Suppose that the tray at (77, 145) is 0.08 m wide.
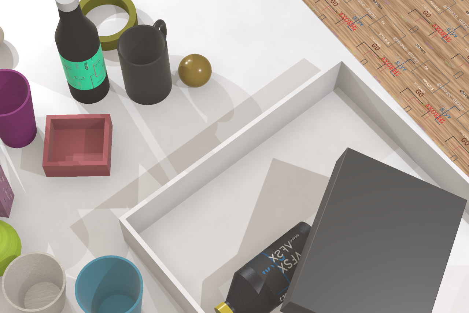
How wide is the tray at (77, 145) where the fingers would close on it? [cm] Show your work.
True span = 8.0 cm (given)
There's nothing to calculate: the width is 8.0 cm.
